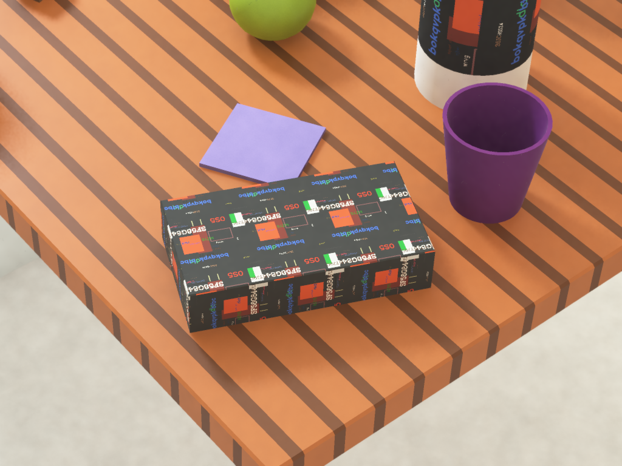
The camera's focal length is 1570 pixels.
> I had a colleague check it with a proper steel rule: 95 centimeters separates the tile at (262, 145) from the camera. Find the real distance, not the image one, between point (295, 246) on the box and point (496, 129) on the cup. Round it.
15 centimeters
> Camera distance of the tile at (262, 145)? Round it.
Based on your figure, 95 centimeters.
